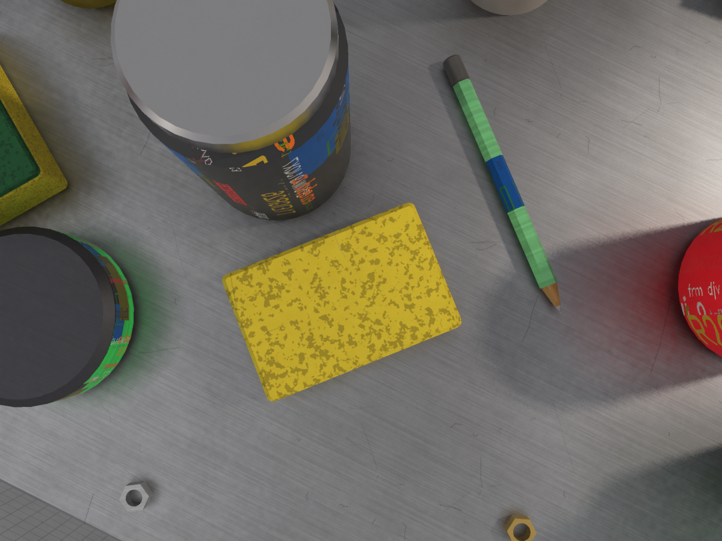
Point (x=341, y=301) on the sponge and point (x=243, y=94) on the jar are 13 centimetres apart.
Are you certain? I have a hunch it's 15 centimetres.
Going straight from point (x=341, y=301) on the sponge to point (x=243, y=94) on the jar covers 13 centimetres.
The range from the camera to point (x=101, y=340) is 31 centimetres.
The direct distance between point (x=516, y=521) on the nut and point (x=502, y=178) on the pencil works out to 17 centimetres.
